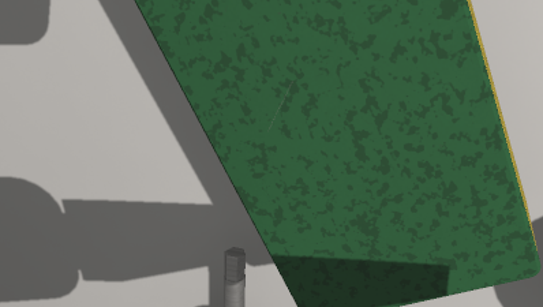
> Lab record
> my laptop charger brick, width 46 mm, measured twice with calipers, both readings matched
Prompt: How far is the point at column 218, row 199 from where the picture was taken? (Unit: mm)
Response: Roughly 204 mm.

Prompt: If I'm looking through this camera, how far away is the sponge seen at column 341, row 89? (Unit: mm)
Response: Roughly 133 mm.

